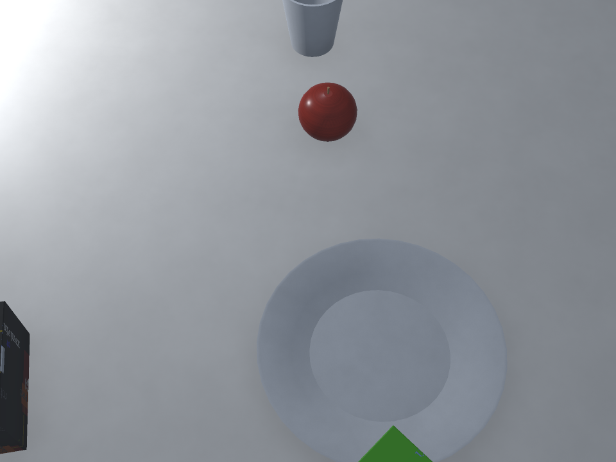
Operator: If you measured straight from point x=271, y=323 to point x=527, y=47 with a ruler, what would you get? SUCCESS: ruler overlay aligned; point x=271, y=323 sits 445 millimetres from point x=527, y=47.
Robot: 445 millimetres.
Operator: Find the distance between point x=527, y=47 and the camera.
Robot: 853 millimetres.
